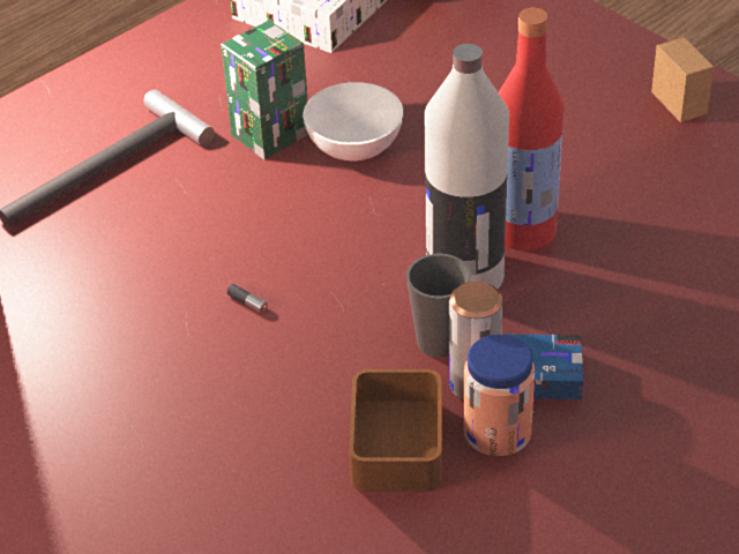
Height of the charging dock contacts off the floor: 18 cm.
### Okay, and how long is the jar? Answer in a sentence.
That's around 13 cm.

